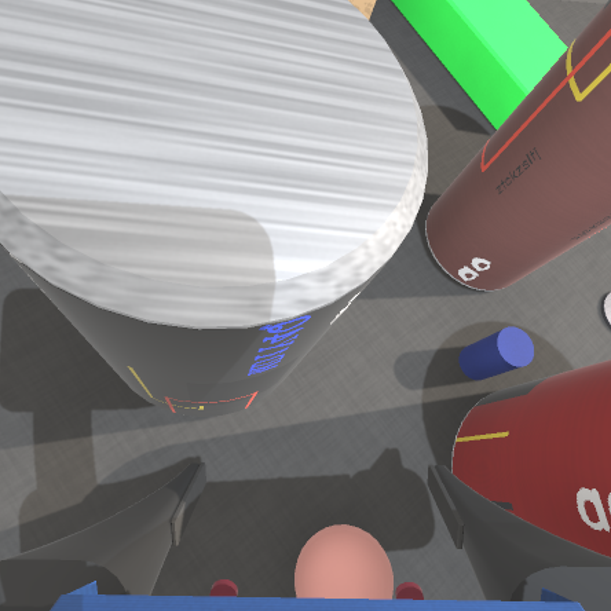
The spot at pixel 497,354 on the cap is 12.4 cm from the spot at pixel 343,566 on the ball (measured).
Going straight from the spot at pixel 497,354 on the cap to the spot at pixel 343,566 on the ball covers 12.4 cm.
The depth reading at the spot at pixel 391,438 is 21.9 cm.
